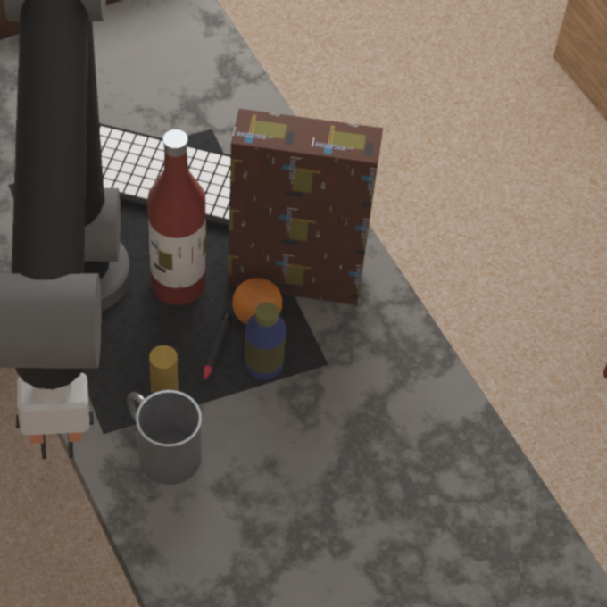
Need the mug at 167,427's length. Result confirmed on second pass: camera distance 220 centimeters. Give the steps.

Depth ≈ 220.0 cm (from the question)
Opposite edges: (163, 391), (168, 484)
Apparent size = √((168 - 163)² + (484 - 391)²) = 93 px
Focal length ≈ 1540 px
Physical size = depth × apparent size / focal length = 220.0 × 93 / 1540 = 13.3 cm
